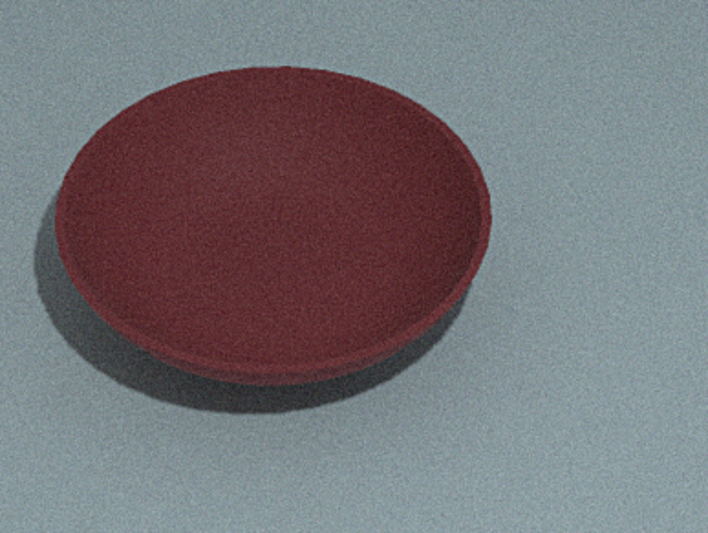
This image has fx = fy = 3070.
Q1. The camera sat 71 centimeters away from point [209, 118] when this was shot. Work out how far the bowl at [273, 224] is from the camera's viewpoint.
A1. 70.5 centimeters.

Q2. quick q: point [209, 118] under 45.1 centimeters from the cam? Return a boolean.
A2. false

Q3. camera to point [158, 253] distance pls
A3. 69.7 centimeters from the camera.

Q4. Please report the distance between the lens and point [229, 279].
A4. Depth: 69.3 centimeters.

